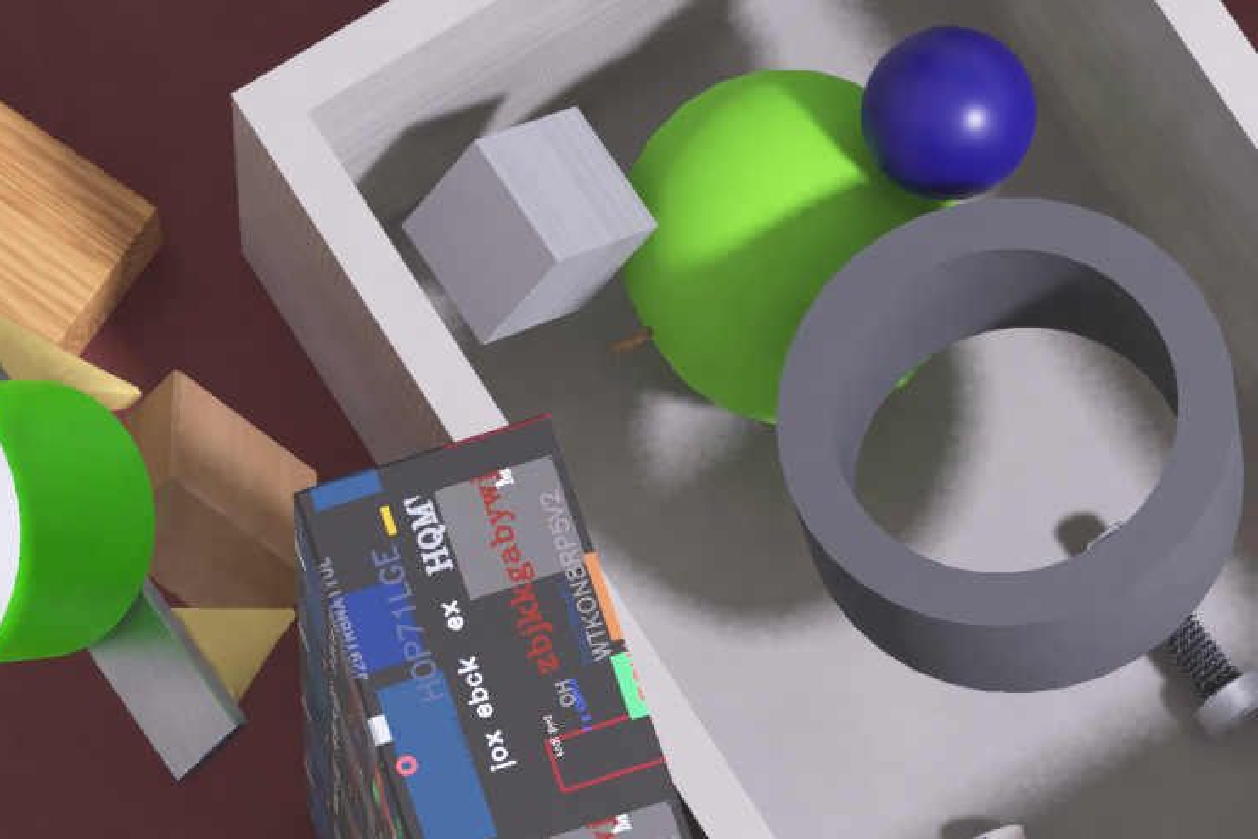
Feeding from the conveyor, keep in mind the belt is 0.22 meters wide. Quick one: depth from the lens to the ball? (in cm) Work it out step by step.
Physical size ≈ 3.9 cm
Edge pixels: (886, 176), (1011, 51)
Apparent size = √((1011 − 886)² + (176 − 51)²) = 177 px
Focal length ≈ 5600 px
Depth = focal length × physical size ÷ apparent size = 5600 × 3.9 ÷ 177 = 123.4 cm
